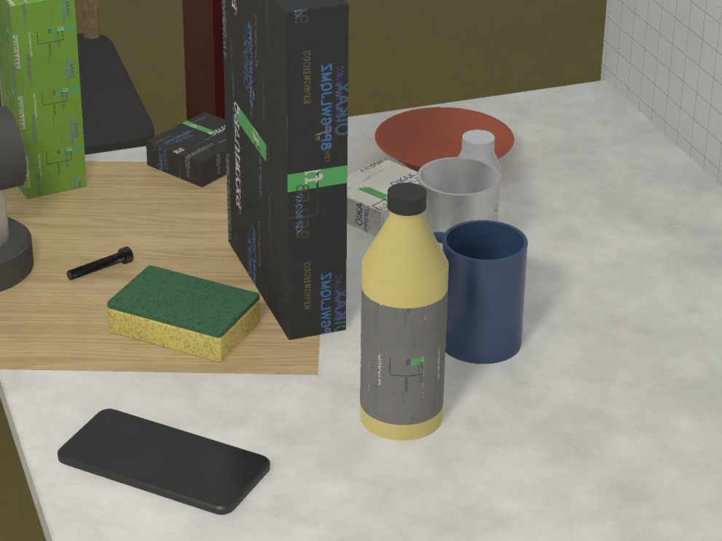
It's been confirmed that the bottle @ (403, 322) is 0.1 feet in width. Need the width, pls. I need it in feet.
0.1 feet
